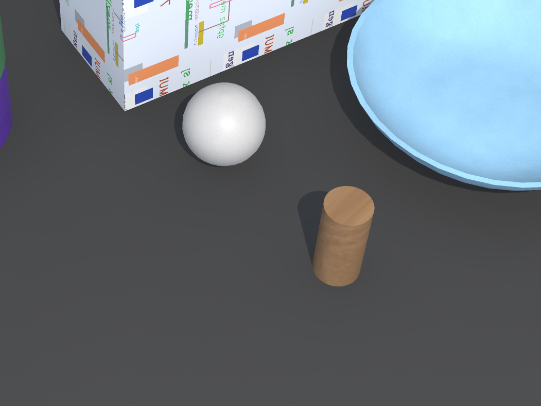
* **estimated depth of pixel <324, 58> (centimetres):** 63.4
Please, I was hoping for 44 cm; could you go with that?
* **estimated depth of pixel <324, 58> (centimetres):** 63.4
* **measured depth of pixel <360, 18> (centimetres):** 61
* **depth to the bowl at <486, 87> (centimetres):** 62.4
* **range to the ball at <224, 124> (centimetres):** 55.1
